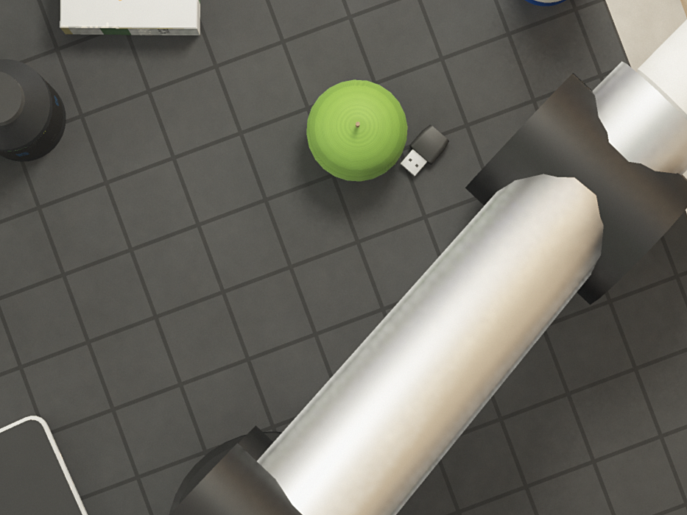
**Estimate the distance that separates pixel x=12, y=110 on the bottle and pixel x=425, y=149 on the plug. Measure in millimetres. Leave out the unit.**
261

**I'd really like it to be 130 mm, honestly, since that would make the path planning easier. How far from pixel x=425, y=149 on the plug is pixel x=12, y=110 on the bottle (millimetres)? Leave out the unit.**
261

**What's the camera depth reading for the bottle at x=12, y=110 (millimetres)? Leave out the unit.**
1218

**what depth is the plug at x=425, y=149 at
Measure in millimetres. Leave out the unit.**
1320

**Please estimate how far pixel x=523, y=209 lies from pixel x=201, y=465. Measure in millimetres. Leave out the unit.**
255

